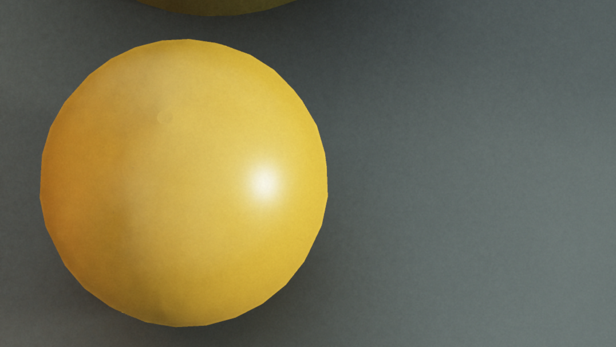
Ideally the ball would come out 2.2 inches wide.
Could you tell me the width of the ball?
roughly 2.6 inches
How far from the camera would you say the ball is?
The ball sits about 14.1 inches away.
